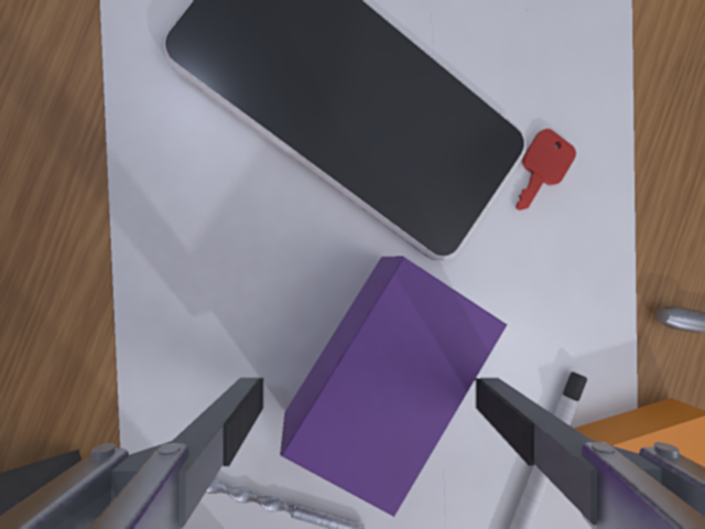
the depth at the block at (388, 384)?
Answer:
approximately 5.3in
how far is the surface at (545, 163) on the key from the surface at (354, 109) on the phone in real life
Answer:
approximately 4in
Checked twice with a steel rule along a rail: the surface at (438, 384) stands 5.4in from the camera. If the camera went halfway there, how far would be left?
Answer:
2.7in
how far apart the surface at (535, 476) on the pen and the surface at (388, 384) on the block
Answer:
approximately 4.3in
